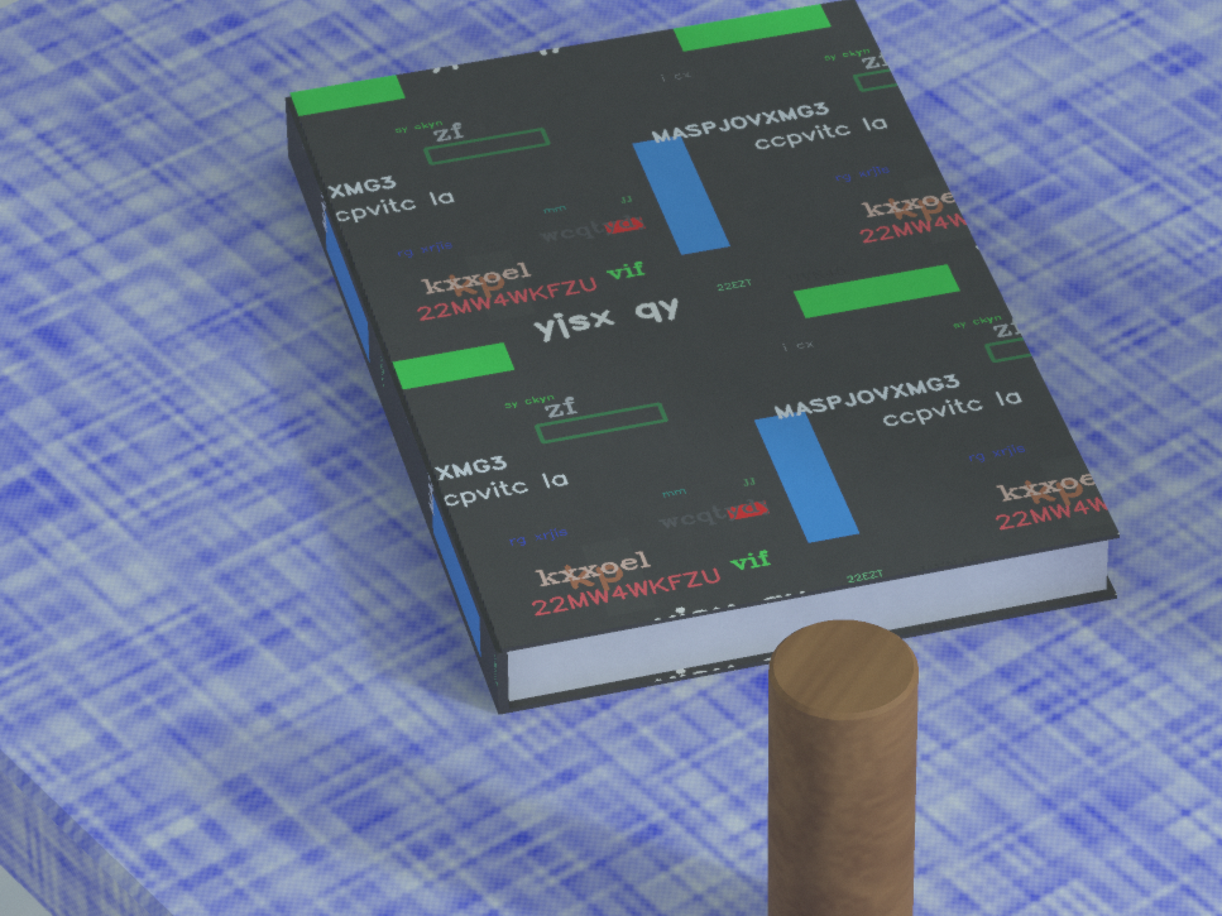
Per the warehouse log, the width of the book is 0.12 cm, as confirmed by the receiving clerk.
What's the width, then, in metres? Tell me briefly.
Roughly 0.12 metres. The 0.12 cm figure must have the wrong number or unit.

